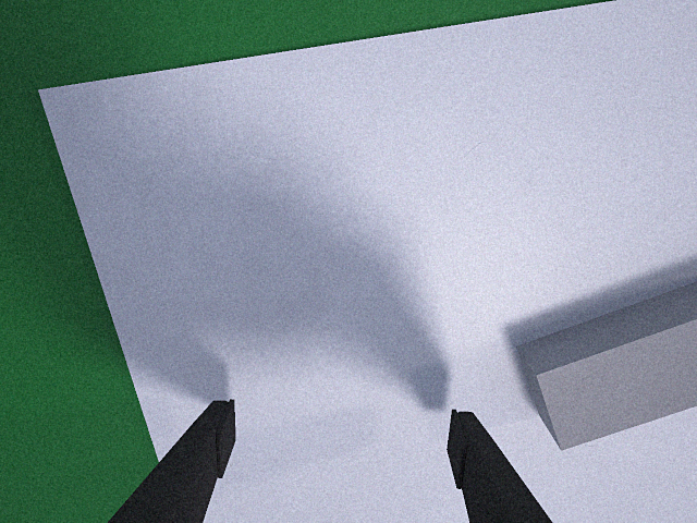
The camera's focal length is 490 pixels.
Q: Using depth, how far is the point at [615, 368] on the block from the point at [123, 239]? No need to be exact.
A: about 7 inches
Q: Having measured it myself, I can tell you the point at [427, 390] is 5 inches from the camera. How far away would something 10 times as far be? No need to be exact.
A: 50 inches
